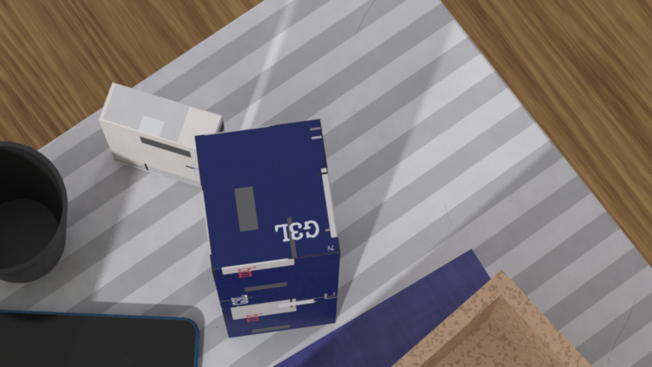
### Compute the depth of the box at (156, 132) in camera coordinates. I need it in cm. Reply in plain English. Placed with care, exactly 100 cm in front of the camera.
100 cm from the camera.

